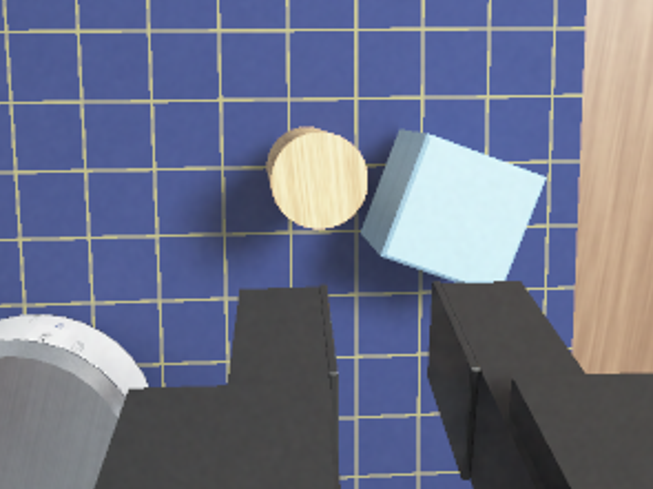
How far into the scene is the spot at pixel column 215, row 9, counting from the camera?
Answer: about 229 mm
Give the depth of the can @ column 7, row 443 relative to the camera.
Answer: about 217 mm
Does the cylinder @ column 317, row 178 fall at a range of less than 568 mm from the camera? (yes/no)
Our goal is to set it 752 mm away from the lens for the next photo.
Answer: yes
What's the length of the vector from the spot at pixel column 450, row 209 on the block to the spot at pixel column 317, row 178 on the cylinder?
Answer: about 45 mm
